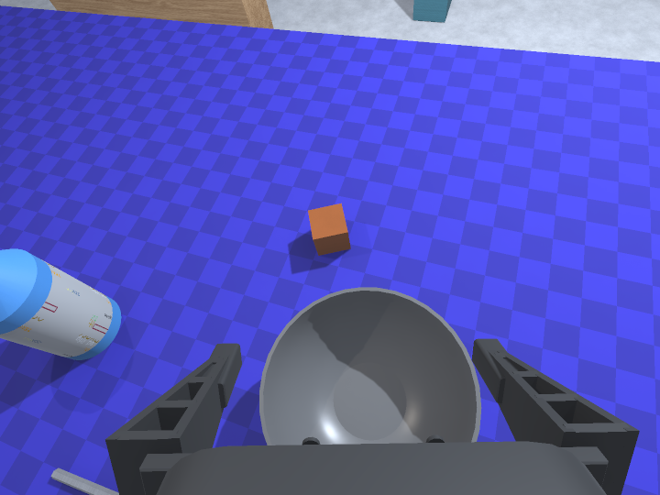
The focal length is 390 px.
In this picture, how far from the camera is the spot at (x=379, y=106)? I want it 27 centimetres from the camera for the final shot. approximately 50.3 centimetres
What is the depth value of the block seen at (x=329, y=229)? approximately 38.4 centimetres
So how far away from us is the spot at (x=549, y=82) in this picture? approximately 48.5 centimetres
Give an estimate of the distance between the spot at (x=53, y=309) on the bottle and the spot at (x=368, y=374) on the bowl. approximately 27.6 centimetres
